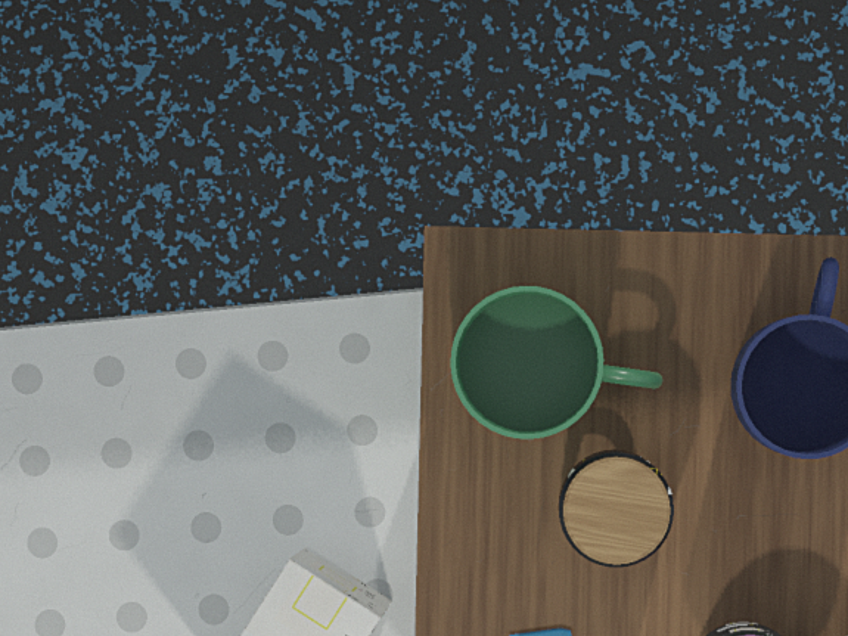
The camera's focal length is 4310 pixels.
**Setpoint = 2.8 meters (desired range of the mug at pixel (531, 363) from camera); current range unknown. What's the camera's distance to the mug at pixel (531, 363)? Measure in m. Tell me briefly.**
Around 2.63 meters.

